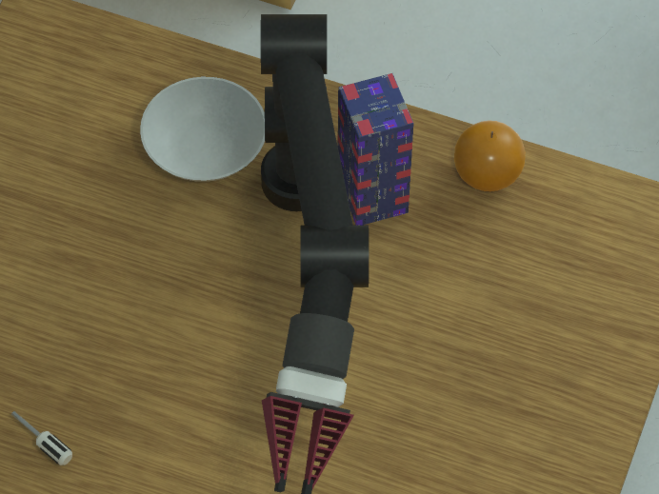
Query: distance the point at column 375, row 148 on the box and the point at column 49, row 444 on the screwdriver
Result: 0.49 m
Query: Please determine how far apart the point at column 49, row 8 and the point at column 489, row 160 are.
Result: 0.61 m
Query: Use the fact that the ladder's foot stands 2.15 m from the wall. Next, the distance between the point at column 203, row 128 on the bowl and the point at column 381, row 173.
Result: 0.27 m
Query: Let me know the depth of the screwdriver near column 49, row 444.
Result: 2.52 m
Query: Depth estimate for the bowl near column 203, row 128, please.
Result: 2.77 m
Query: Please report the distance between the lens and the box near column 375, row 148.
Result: 2.57 m
